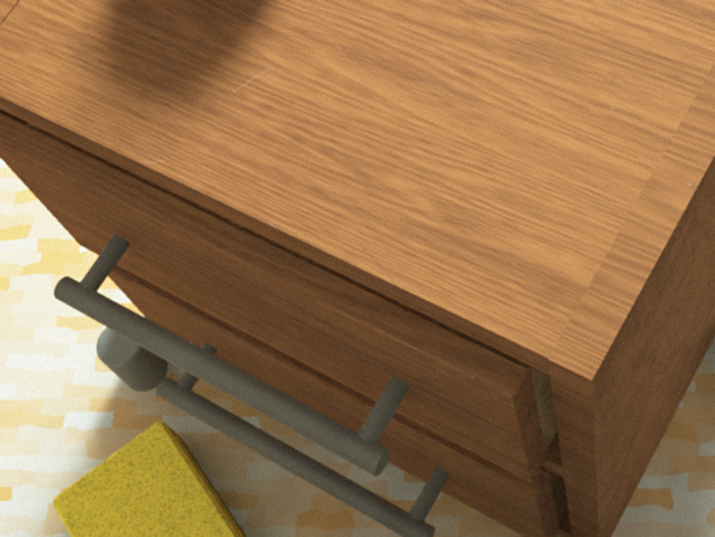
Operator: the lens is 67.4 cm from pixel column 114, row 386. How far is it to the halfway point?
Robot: 33.7 cm
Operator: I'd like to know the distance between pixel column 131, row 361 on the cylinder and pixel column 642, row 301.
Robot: About 34.1 cm
